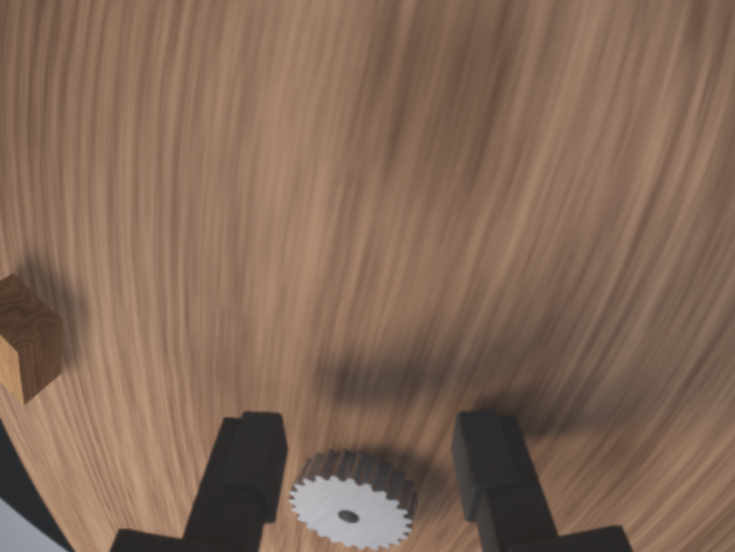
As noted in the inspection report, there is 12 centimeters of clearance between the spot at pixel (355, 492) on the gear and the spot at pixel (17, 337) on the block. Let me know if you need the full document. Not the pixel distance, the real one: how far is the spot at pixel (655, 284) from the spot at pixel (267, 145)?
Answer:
Around 9 centimeters
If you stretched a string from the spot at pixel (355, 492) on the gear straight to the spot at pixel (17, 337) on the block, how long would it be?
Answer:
12 centimeters
